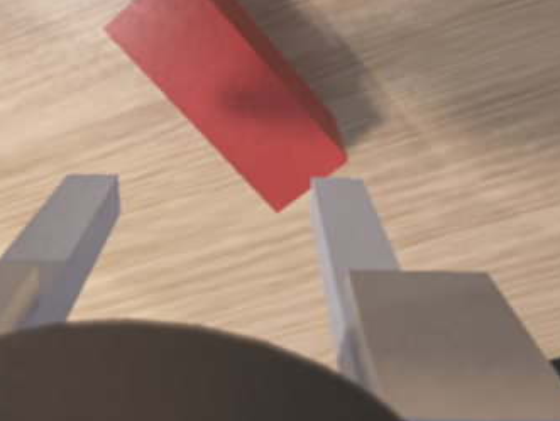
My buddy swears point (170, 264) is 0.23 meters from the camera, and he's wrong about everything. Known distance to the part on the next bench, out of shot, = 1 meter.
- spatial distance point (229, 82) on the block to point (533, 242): 0.189 meters
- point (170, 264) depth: 0.309 meters
